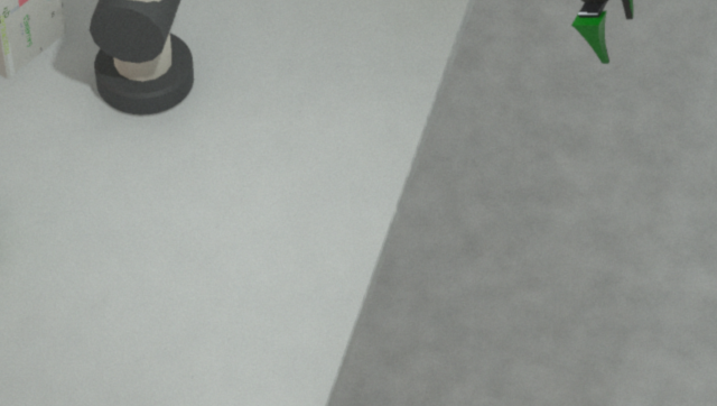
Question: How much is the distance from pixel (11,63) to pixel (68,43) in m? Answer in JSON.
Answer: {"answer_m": 0.08}

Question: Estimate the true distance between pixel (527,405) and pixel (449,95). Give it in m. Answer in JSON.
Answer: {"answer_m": 0.63}

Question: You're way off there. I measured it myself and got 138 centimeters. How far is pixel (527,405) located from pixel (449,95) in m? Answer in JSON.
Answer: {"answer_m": 1.38}

